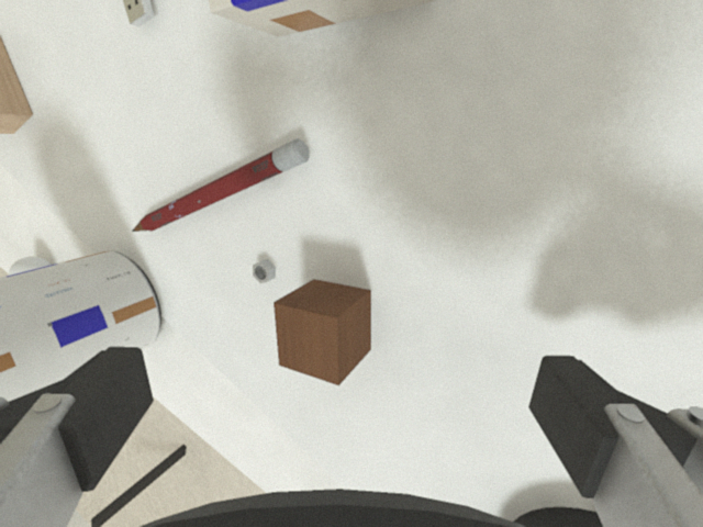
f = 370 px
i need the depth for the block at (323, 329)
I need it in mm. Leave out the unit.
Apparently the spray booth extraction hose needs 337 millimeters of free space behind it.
130
